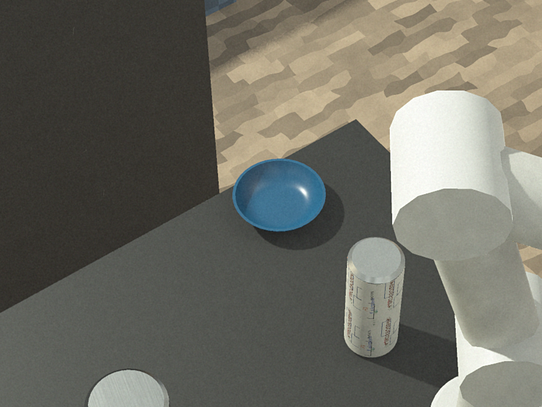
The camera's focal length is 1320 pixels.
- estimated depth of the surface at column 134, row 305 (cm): 133.9
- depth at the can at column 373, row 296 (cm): 120.8
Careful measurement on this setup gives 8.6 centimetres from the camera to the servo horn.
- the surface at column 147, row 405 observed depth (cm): 114.1
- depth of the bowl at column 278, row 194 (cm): 142
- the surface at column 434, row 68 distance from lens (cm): 260.1
